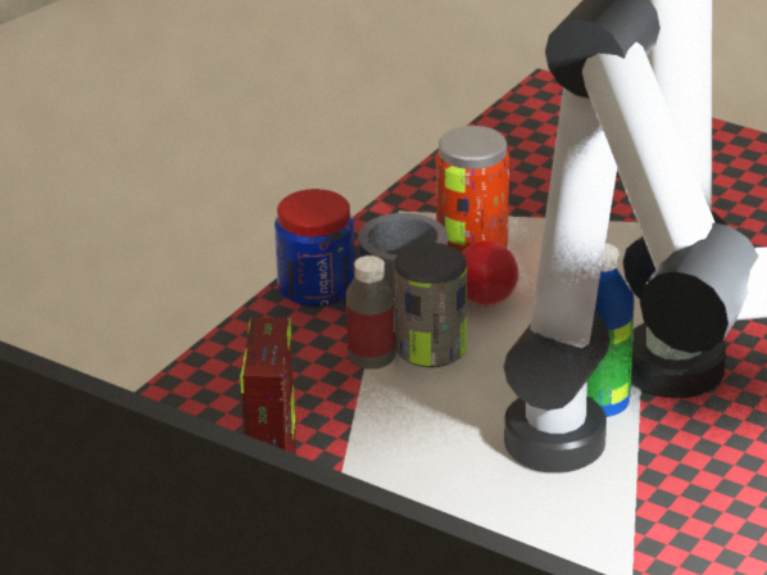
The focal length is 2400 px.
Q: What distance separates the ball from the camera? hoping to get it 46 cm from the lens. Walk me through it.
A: True size ≈ 5.3 cm
Edge pixels: (467, 275), (517, 269)
Size in pixels = √((517 - 467)² + (275 - 269)²) = 50 px
Distance = focal length · true size / size in pixels = 2400 · 5.3 / 50 = 254.4 cm
